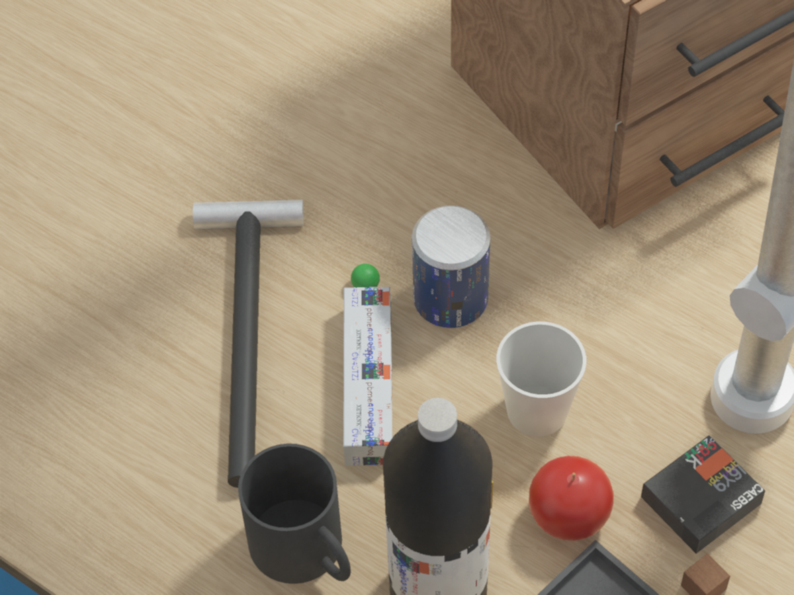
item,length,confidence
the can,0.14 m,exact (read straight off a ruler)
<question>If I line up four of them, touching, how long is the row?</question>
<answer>0.56 m.</answer>
